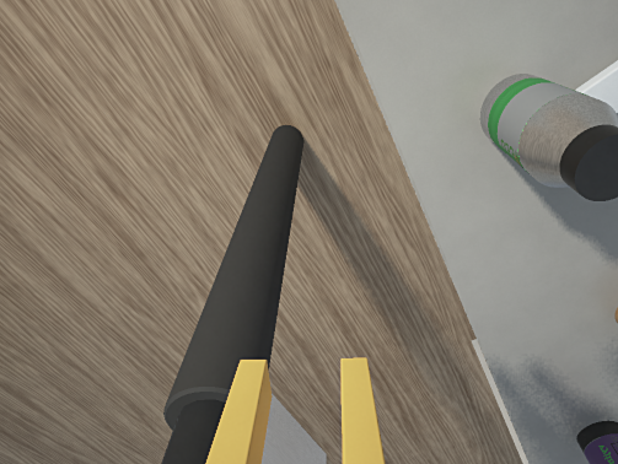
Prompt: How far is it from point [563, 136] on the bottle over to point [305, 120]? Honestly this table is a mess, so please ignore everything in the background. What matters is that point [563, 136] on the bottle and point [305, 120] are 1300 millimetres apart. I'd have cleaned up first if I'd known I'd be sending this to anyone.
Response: 1300 millimetres

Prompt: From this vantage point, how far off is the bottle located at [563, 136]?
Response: 230 millimetres

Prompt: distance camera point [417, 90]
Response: 327 millimetres

